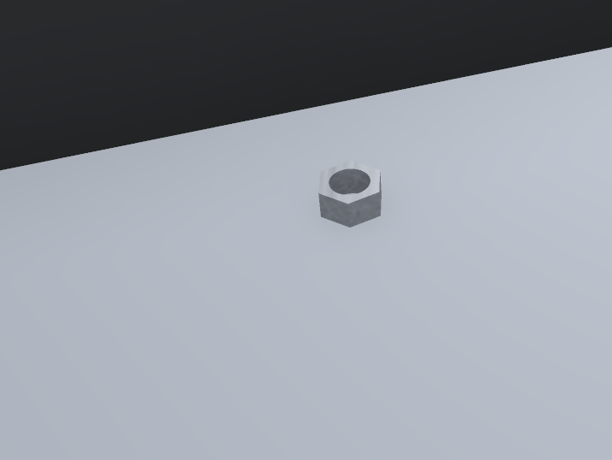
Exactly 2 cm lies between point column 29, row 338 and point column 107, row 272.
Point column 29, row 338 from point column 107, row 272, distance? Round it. 2 cm
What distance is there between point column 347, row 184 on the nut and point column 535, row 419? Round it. ~7 cm
